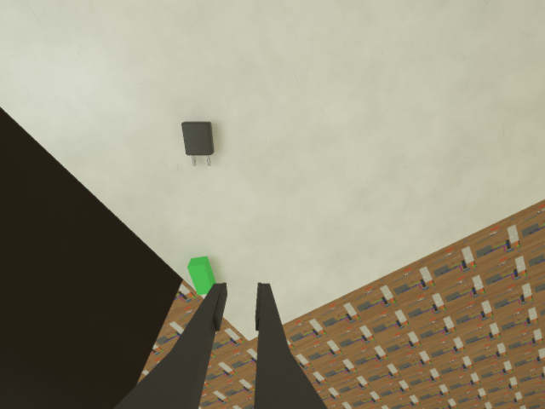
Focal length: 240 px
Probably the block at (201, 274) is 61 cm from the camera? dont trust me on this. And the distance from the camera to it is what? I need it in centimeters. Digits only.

36.4

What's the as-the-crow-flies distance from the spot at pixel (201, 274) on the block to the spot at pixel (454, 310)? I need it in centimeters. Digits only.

175.1

